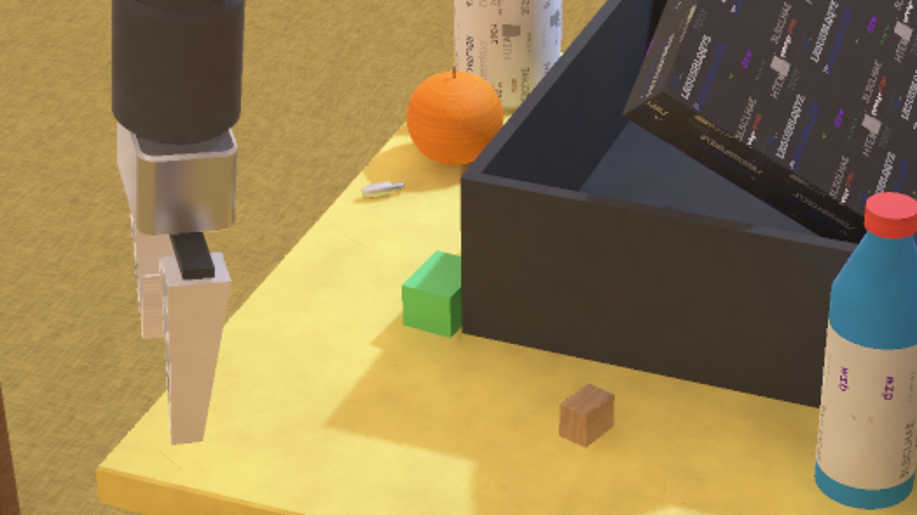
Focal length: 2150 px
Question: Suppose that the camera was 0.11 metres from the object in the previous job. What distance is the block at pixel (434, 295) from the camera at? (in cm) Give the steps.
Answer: Physical size: about 4.0 cm
Edge pixels: (402, 294), (460, 294)
Apparent size = 460 - 402 = 58 px
Depth = focal length * physical size / apparent size = 2150 * 4.0 / 58 = 148.3 cm
